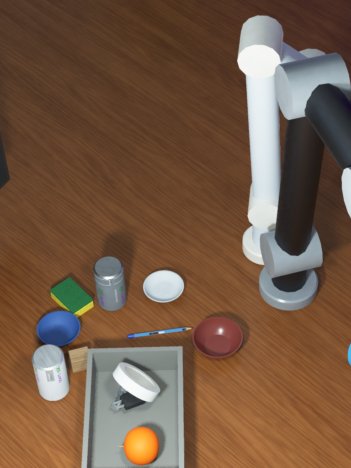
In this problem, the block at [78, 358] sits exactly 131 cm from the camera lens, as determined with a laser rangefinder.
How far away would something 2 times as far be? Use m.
2.62 meters
